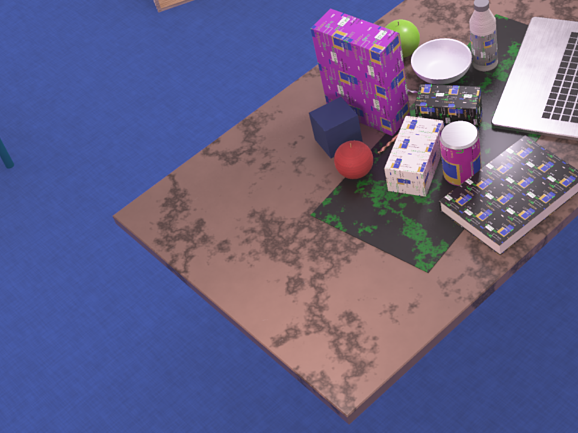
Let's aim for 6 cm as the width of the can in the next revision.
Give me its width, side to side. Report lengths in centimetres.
7 cm.
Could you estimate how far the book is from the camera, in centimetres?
206 cm.
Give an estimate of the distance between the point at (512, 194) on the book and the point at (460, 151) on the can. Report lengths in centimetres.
13 cm.
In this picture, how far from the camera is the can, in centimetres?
205 cm.
